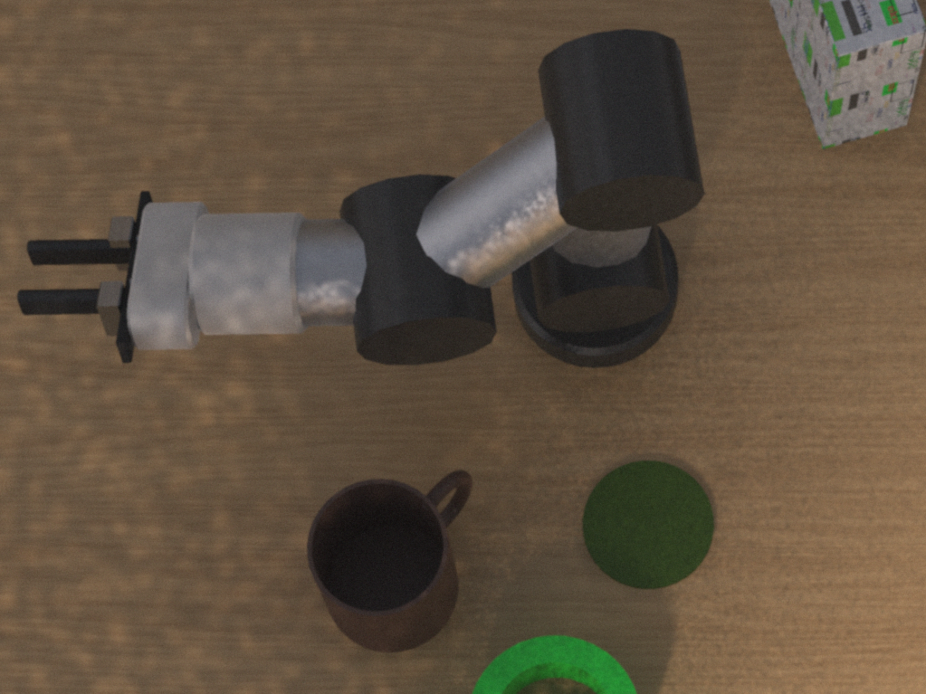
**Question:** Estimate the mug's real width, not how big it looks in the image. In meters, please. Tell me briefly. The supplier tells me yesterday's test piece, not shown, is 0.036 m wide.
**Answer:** Edge to edge, the mug spans 0.1 m.

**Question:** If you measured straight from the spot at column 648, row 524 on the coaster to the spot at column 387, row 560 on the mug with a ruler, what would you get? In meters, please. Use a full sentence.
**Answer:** From the spot at column 648, row 524 on the coaster to the spot at column 387, row 560 on the mug it is 0.18 m.

